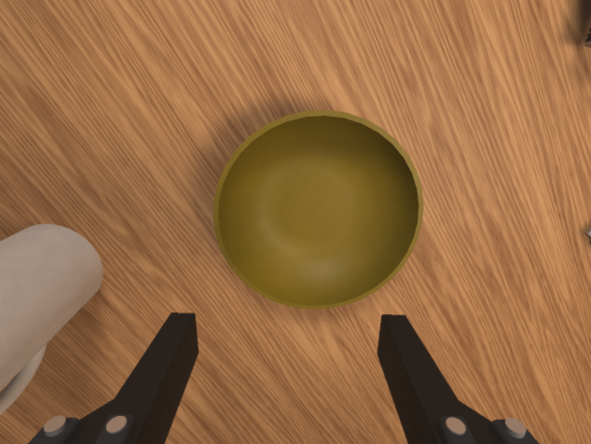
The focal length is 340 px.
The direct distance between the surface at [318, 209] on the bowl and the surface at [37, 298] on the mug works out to 17.1 cm.
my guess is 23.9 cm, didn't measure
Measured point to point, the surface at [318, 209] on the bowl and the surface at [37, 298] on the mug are 17.1 cm apart.
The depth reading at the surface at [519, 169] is 22.9 cm.
